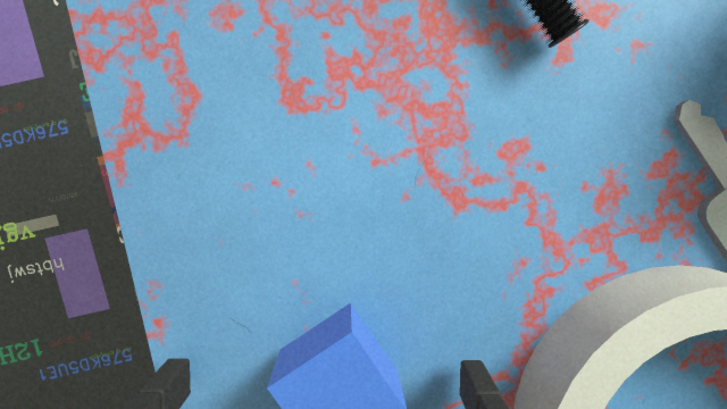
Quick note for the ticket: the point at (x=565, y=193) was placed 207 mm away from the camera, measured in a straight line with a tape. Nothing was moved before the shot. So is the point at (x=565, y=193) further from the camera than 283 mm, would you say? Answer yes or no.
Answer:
no
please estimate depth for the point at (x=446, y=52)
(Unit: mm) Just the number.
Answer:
200
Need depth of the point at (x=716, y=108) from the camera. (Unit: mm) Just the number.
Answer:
206
